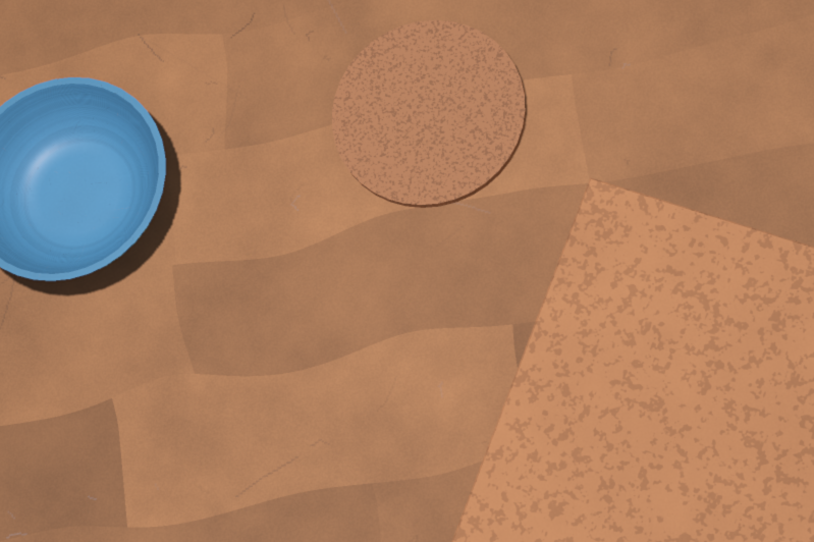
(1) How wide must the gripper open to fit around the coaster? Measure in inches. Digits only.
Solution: 3.3
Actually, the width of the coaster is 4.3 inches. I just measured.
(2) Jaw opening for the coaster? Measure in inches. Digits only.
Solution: 4.3
